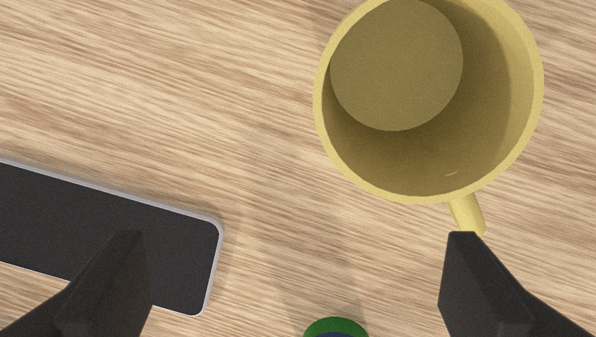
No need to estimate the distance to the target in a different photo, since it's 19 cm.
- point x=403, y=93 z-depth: 24 cm
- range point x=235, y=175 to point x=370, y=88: 9 cm
